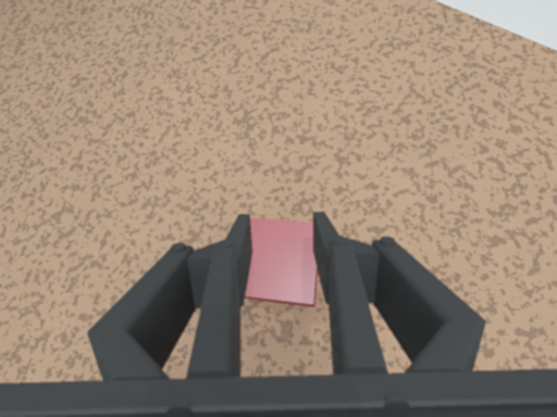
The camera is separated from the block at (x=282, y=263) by 15.8 cm.
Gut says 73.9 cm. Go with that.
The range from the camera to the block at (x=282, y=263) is 15.8 cm.
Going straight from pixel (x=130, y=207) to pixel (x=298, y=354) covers 16.8 cm.
